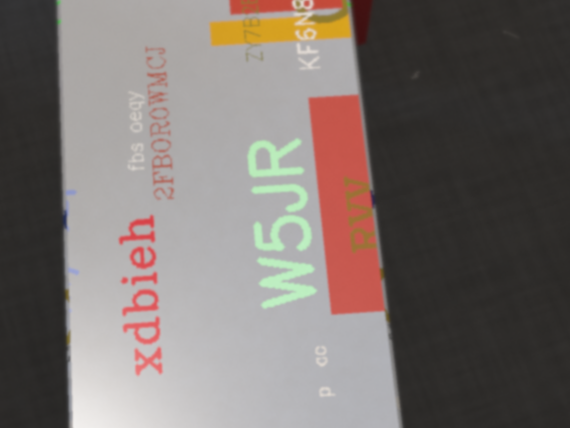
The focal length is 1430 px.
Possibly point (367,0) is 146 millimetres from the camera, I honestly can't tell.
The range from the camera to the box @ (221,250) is 308 millimetres.
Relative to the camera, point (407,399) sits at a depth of 369 millimetres.
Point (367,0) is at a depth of 394 millimetres.
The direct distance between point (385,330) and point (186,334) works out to 42 millimetres.
